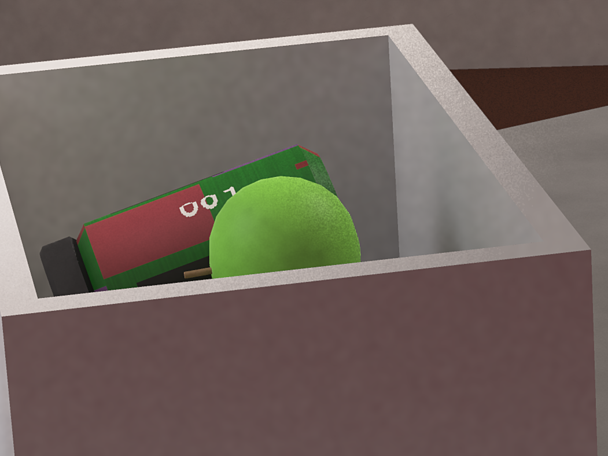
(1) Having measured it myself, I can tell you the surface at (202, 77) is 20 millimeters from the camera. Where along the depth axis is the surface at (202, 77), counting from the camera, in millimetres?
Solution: 20 millimeters can't be right. It looks like about 1363 millimeters.
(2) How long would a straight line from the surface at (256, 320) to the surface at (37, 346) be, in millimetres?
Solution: 74 millimeters
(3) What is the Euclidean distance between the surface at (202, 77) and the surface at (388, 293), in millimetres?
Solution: 288 millimeters
